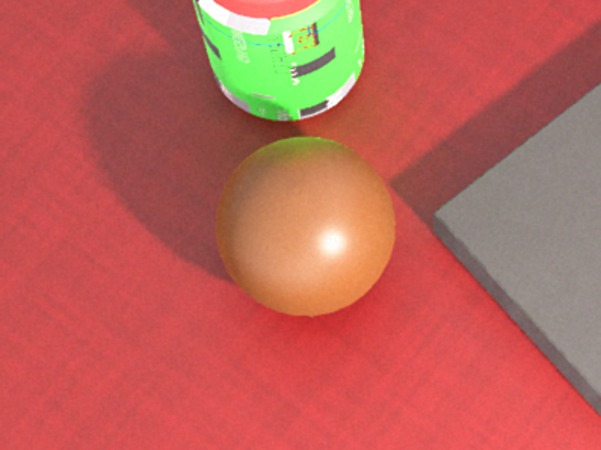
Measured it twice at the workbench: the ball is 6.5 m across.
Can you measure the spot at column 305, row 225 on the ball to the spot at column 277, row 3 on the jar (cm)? 7.9cm.
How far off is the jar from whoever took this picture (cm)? 62.9cm.
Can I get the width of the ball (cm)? That 6.5 m doesn't fit this picture. I'd estimate 6.5cm.
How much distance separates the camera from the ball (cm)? 63.2cm.
